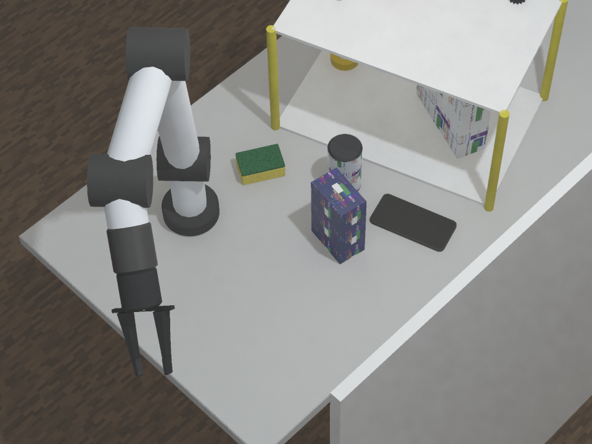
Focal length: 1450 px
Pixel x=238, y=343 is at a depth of 8.6 ft.
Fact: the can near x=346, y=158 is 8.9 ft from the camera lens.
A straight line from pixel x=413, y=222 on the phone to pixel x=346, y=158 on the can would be 0.6 ft long.
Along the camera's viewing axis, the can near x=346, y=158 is 8.9 ft out.
